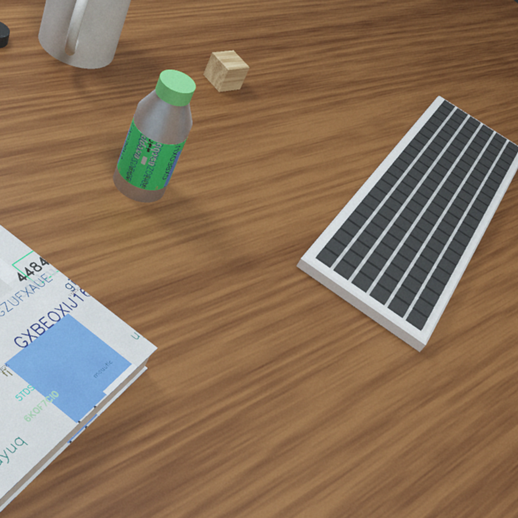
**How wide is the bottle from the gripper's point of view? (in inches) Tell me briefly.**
Around 1.8 inches, I'd say.

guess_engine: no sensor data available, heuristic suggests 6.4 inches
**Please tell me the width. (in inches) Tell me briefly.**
I'd put it at 1.8 inches.

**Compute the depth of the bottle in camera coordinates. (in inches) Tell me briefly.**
Maybe 25.3 inches.

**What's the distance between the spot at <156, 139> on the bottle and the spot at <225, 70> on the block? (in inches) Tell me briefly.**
It comes to 9.1 inches.

